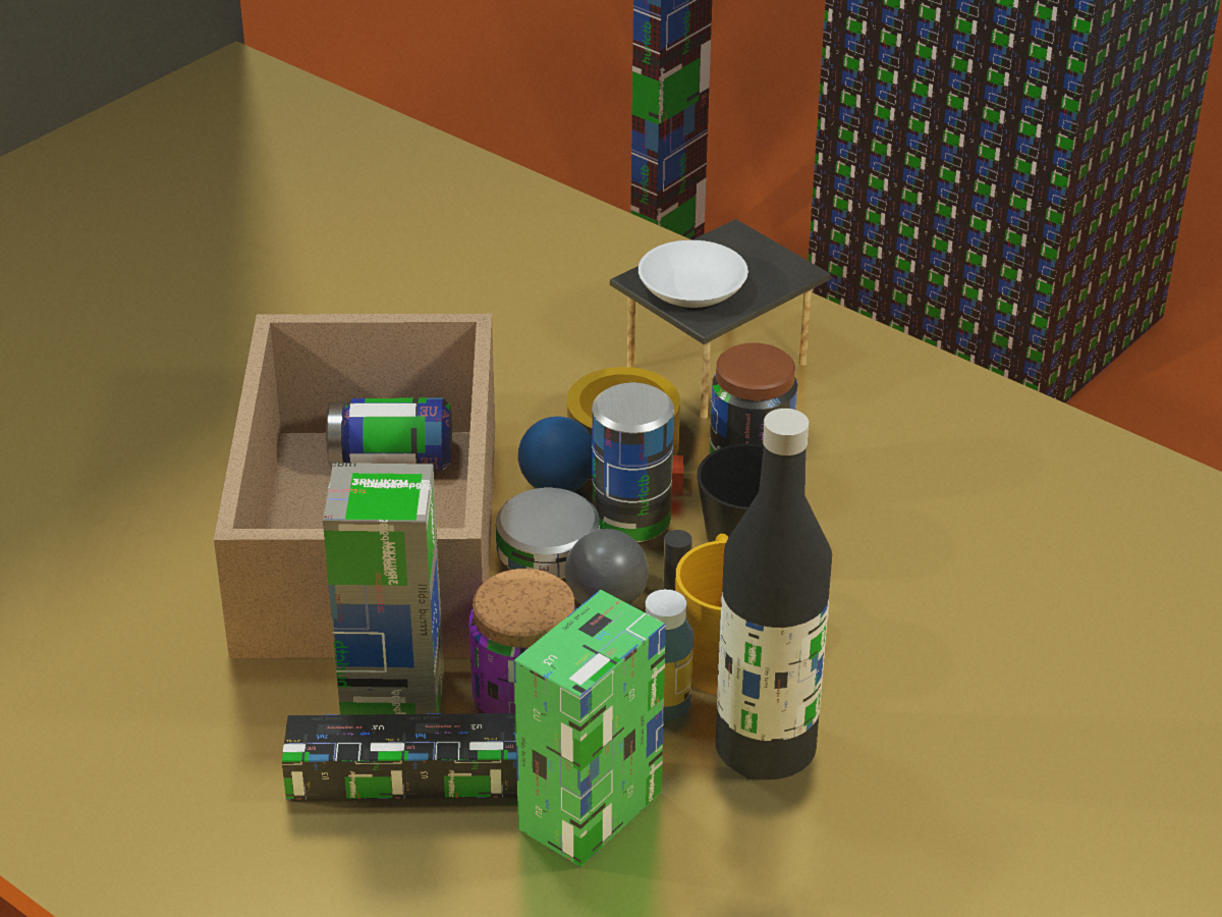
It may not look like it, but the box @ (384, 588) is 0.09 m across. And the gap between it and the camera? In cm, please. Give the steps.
Real size: about 9.0 cm (as stated)
Edges: (329, 591), (439, 585)
Size in the image = sqrt((439 - 329)^2 + (591 - 585)^2) = 110 px
Focal length: about 2330 px
Distance = focal length * real size / size in the image = 2330 * 9.0 / 110 = 190.6 cm
